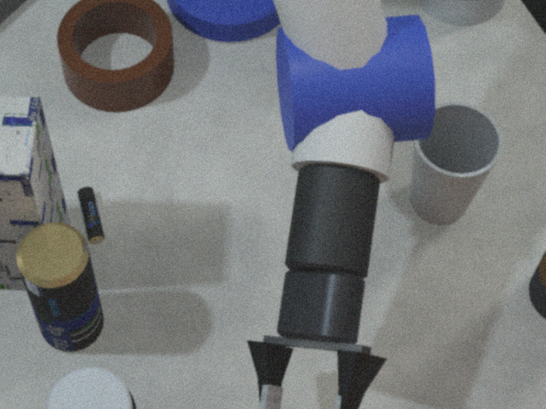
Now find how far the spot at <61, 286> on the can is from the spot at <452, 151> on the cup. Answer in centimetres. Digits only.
36.3
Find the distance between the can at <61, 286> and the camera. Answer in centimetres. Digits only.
86.5
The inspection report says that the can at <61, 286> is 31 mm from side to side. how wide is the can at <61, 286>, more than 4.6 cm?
nope
